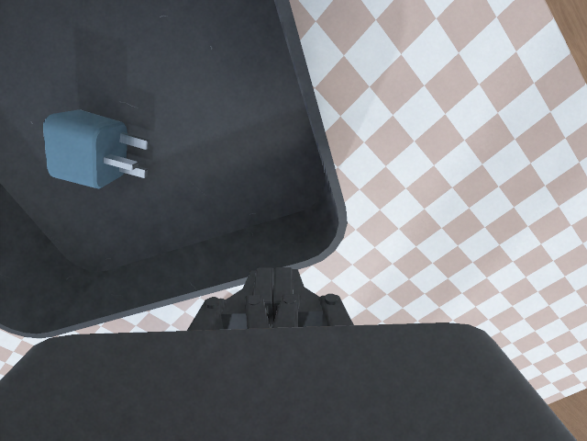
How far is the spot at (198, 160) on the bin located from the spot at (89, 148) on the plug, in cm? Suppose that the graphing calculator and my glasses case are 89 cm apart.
7 cm
